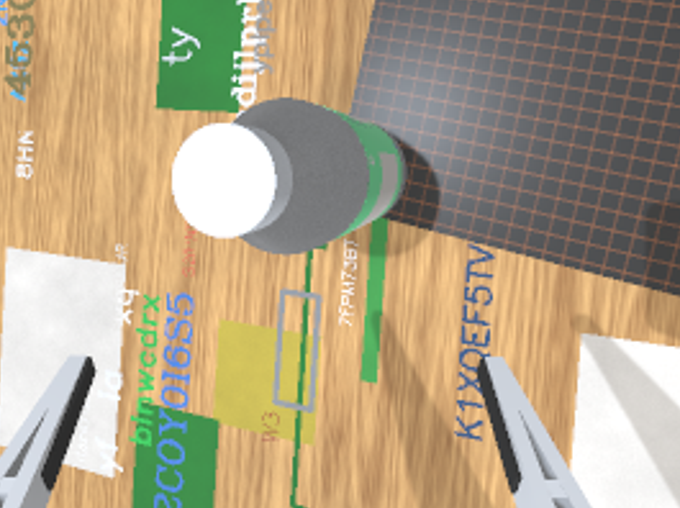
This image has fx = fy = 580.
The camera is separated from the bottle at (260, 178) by 0.145 m.
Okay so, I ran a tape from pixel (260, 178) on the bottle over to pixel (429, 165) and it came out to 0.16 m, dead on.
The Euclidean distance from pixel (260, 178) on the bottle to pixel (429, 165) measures 0.16 m.
